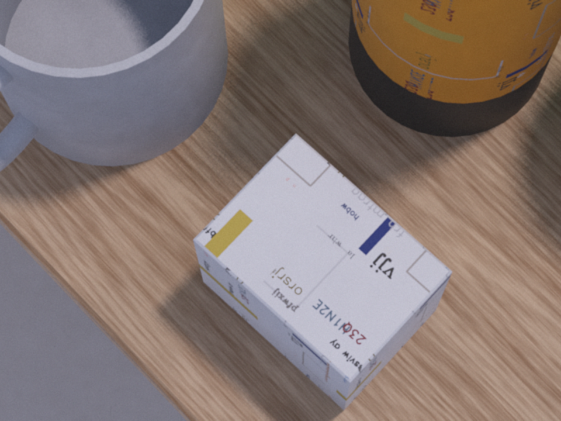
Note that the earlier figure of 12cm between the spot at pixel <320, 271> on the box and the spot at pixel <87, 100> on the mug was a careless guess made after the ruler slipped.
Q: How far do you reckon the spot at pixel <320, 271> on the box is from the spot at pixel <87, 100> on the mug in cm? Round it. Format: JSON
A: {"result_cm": 9}
